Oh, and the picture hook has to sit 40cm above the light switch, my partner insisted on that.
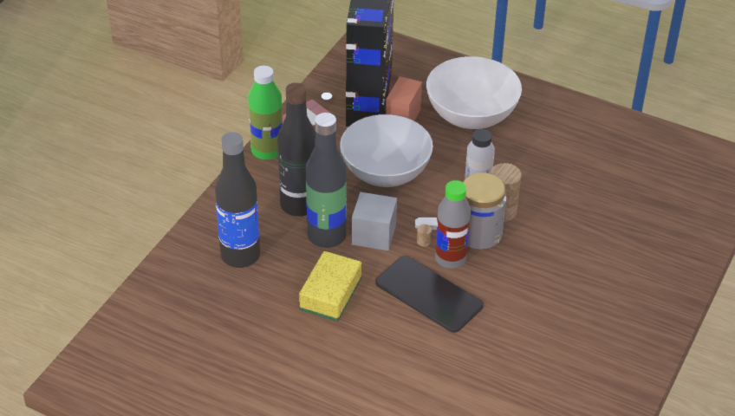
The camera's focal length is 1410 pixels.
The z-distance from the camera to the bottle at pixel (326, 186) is 206cm.
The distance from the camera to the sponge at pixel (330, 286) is 204cm.
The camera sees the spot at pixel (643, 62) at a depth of 346cm.
